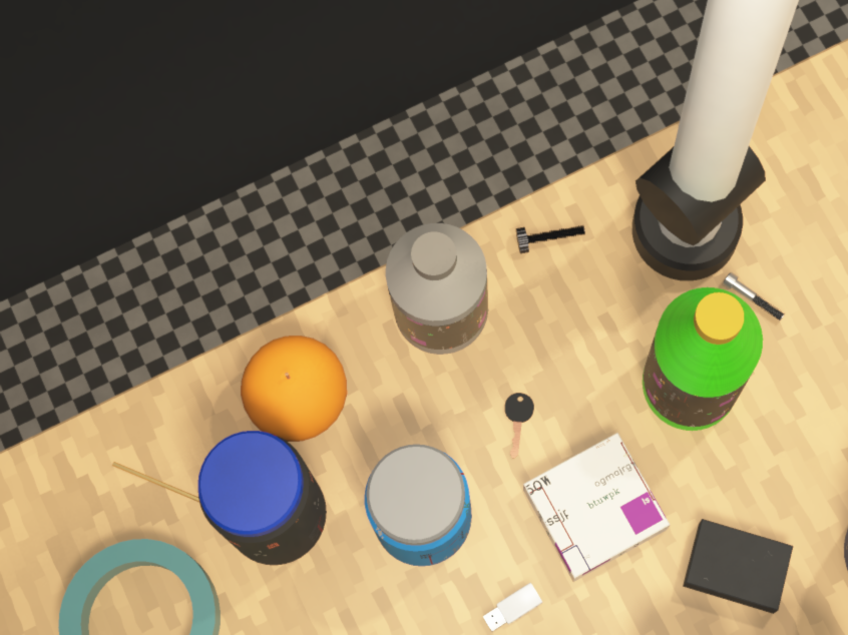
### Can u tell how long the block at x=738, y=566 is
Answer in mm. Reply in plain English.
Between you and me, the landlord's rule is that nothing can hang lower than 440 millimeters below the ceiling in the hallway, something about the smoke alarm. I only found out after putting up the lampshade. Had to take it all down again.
Along its longest axis, the block at x=738, y=566 measures 66 millimeters.

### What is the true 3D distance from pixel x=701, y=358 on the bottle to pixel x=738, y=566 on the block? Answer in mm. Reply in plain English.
The distance from pixel x=701, y=358 on the bottle to pixel x=738, y=566 on the block is 178 millimeters.

